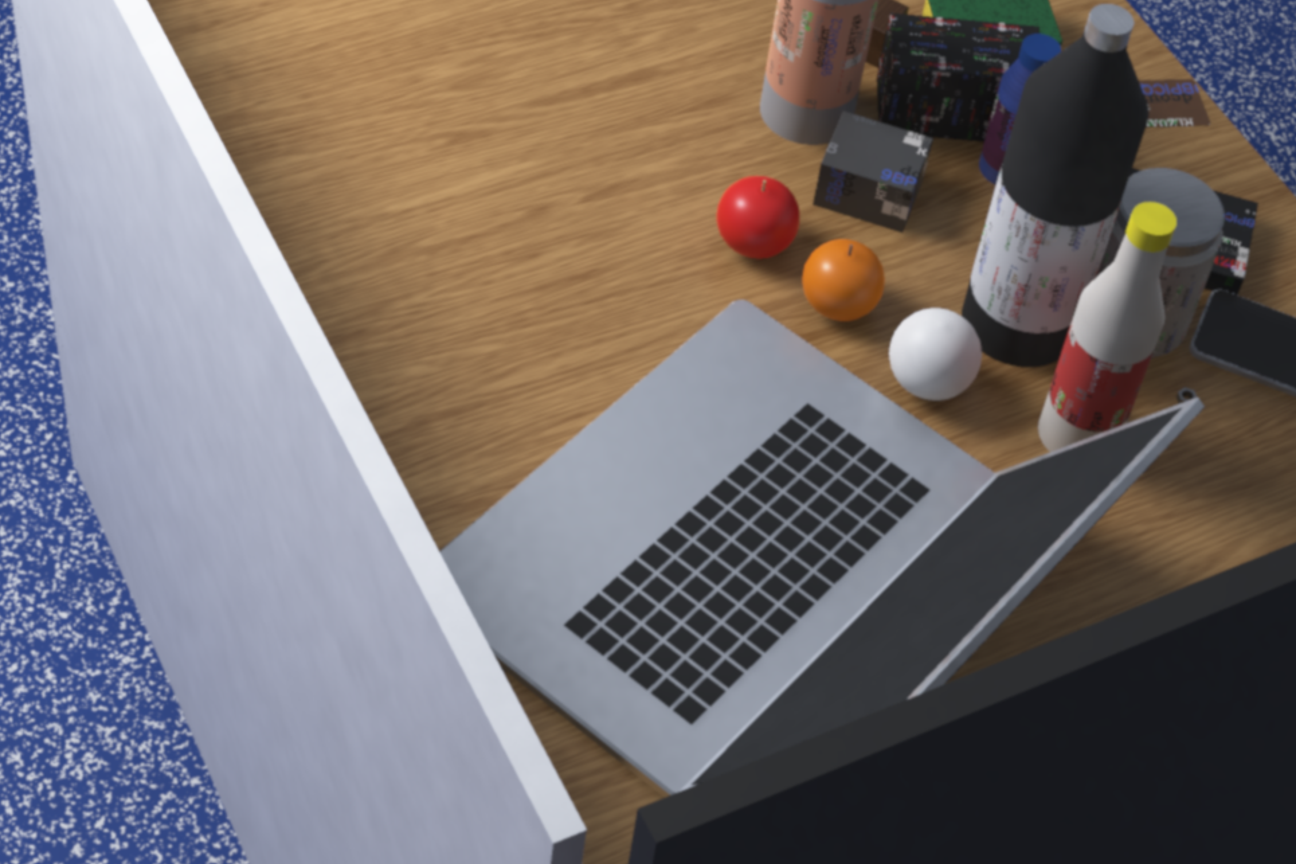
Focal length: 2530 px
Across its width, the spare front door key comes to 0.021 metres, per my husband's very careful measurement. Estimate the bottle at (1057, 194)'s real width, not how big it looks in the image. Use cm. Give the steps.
Depth ≈ 176.7 cm
Opposite edges: (1002, 165), (1119, 204)
Apparent size = √((1119 - 1002)² + (204 - 165)²) = 123 px
True size = depth × apparent size / focal length = 176.7 × 123 / 2530 = 8.6 cm
